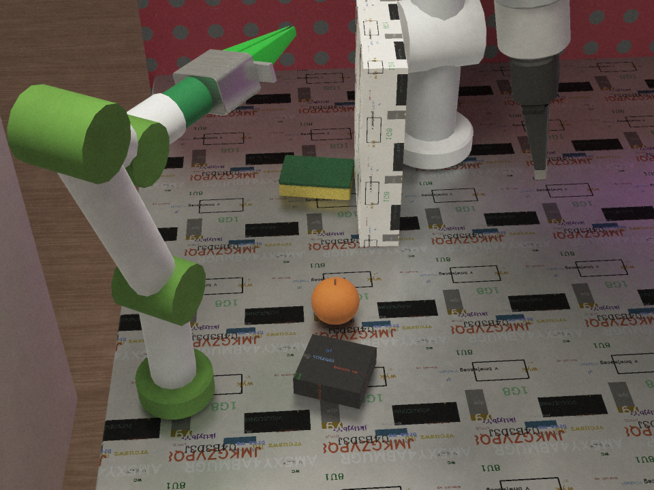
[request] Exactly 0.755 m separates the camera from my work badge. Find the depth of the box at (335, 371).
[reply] 1.117 m
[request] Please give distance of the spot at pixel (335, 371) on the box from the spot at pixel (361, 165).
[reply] 0.279 m
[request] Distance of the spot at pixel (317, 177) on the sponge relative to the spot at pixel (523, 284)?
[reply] 0.34 m
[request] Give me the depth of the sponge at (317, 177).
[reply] 1.401 m
